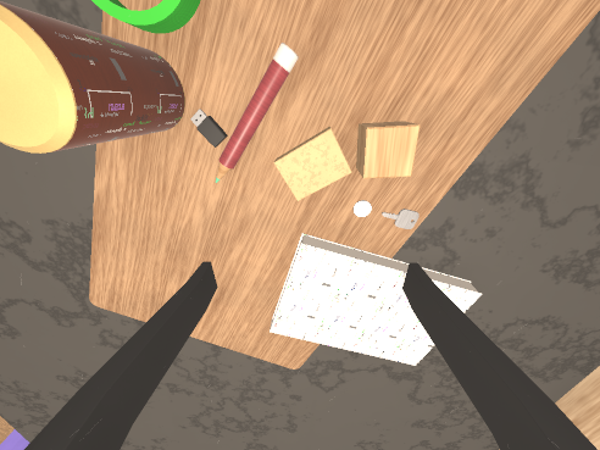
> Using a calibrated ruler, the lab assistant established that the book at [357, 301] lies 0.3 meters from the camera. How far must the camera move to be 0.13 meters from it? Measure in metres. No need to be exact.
0.17 meters
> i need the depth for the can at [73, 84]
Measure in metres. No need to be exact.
~0.12 meters
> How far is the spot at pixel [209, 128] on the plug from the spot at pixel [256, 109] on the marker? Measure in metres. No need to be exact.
~0.05 meters
